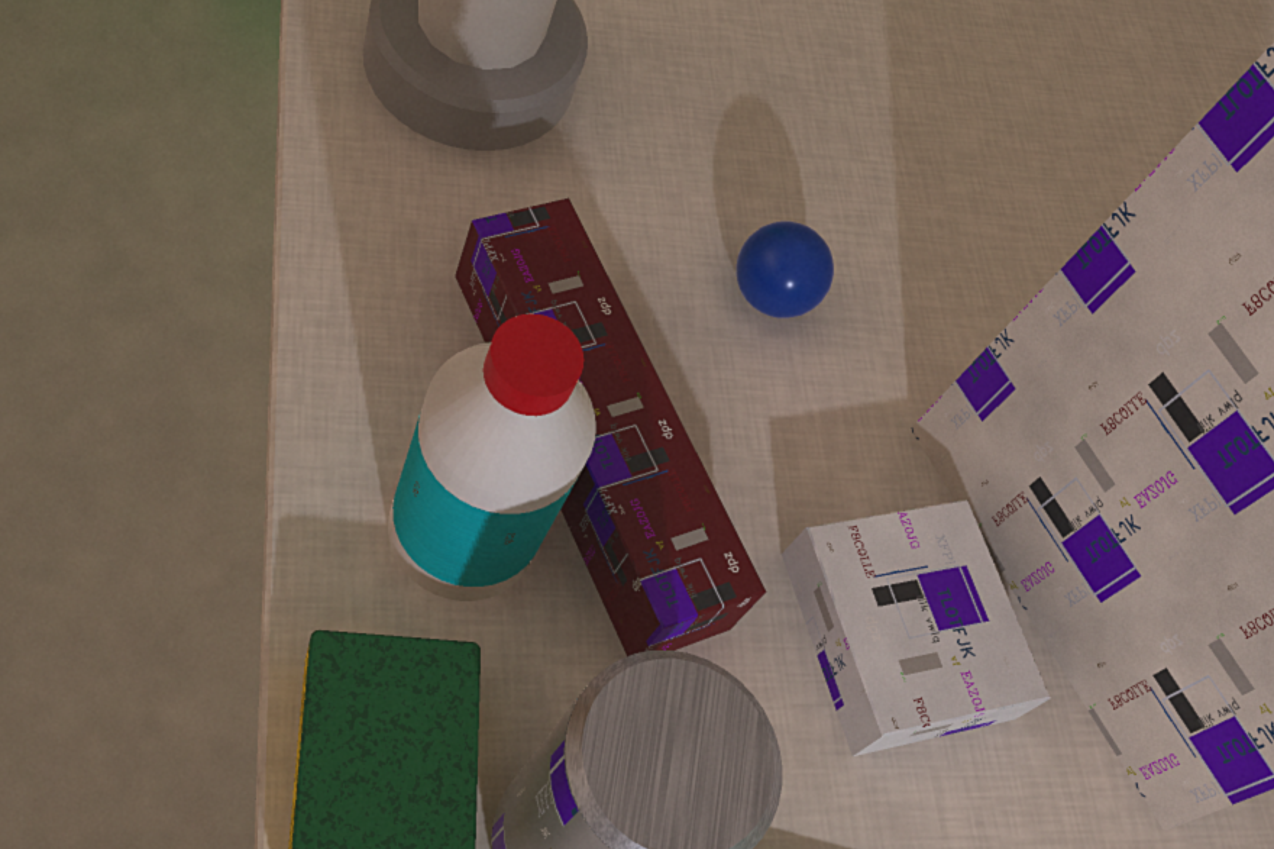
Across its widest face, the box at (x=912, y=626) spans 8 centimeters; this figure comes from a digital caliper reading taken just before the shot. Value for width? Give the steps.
True size = 8.0 cm (given)
No estimate is needed, so the answer is 8.0 cm.
